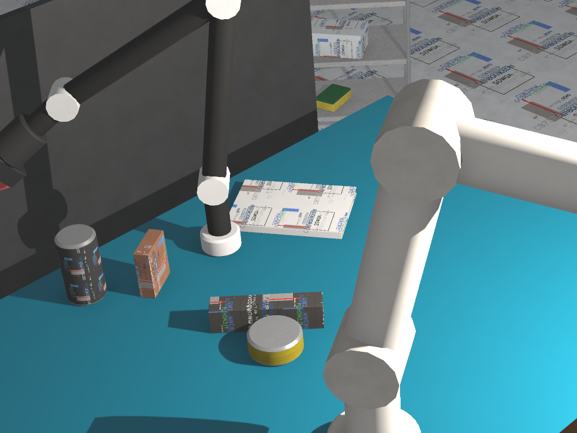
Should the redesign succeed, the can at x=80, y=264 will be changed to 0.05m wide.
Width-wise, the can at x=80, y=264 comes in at 0.07m.
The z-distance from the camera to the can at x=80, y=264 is 1.88m.
